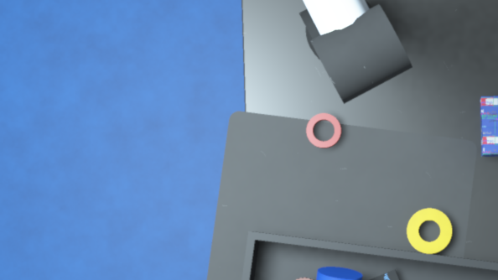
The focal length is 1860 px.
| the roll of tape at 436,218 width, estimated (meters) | 0.06 |
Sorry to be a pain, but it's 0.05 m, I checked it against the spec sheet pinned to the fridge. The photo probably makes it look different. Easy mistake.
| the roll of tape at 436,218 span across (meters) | 0.05 |
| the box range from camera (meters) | 2.07 |
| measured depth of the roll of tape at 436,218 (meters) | 2.1 |
